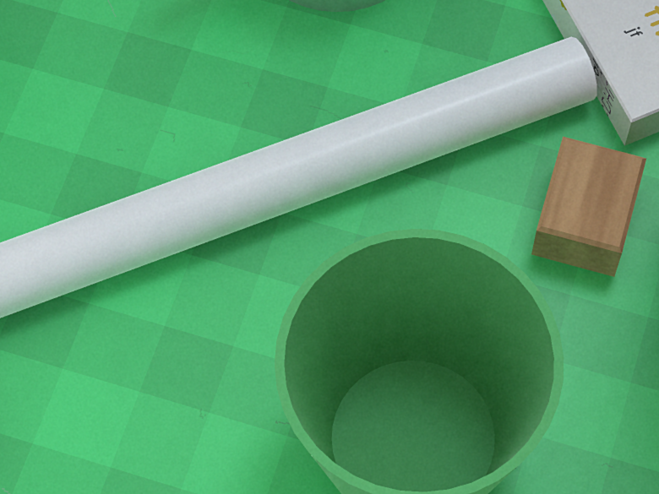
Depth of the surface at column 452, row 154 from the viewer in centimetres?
The depth is 69.1 centimetres.

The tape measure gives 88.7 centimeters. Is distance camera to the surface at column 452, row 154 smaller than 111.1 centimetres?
Yes

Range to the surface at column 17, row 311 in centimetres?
The depth is 84.7 centimetres.

